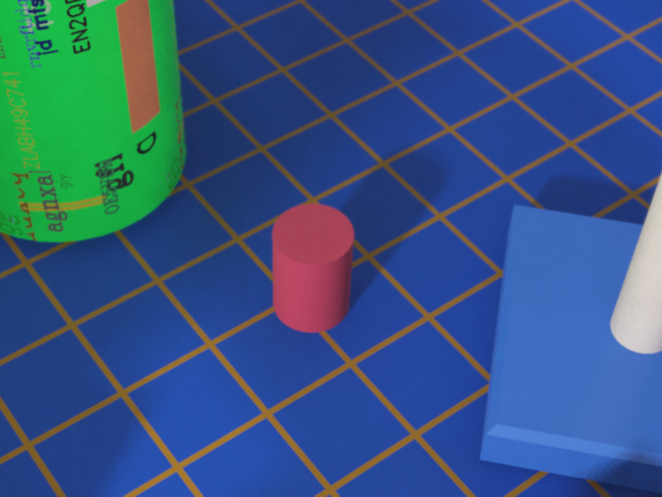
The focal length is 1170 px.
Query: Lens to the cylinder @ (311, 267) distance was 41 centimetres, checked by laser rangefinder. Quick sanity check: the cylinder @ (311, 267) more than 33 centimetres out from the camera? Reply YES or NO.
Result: YES
